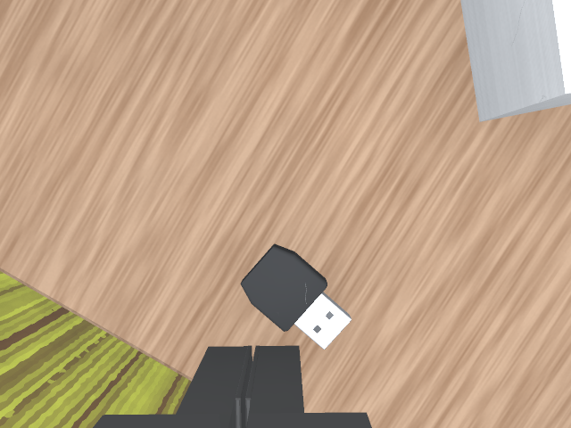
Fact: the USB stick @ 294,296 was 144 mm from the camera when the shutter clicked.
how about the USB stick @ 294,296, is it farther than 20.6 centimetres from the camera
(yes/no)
No
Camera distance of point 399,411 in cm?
The camera is 15.8 centimetres from point 399,411.
